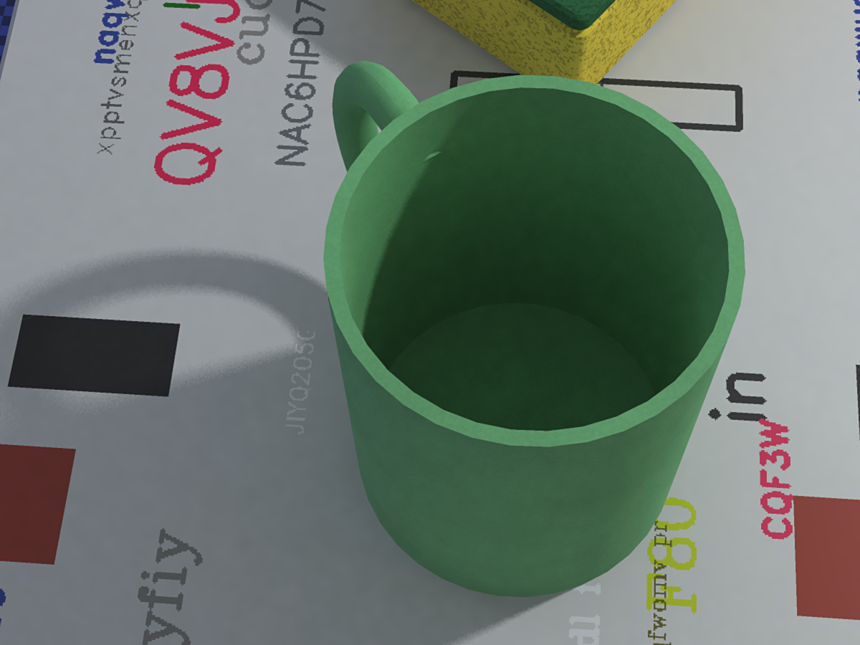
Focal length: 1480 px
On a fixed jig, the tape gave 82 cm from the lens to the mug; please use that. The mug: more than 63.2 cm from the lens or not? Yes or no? Yes
